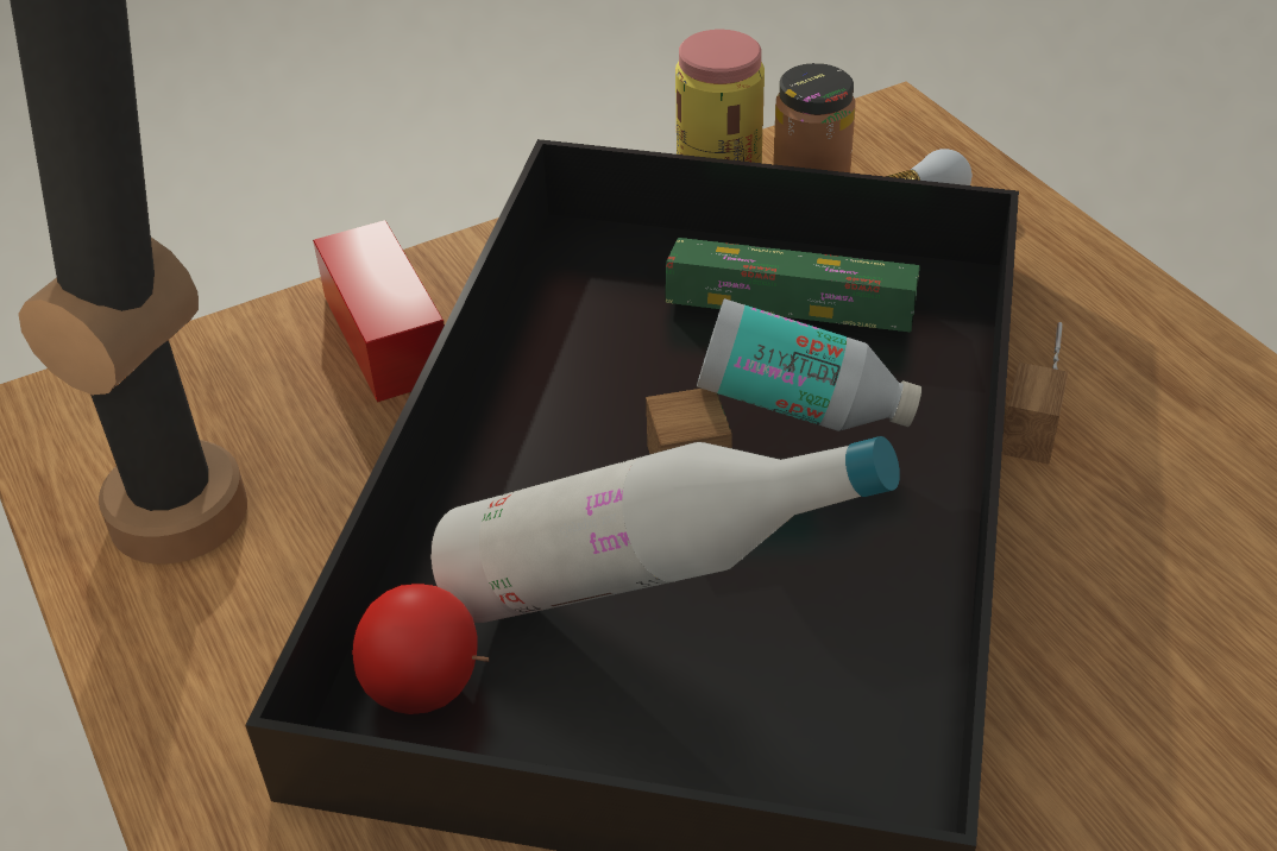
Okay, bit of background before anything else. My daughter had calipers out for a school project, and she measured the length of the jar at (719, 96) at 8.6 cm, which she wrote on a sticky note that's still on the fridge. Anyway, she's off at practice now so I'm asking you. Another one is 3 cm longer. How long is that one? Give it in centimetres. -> 11.6 cm.
